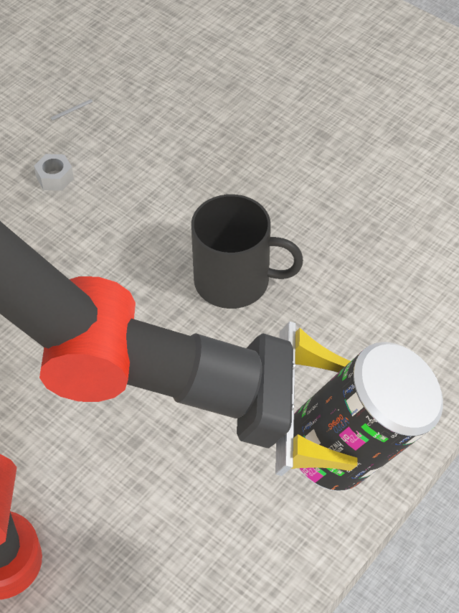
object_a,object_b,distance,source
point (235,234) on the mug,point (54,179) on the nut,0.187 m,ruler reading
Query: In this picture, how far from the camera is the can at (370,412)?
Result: 0.672 m
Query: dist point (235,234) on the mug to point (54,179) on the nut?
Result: 0.187 m
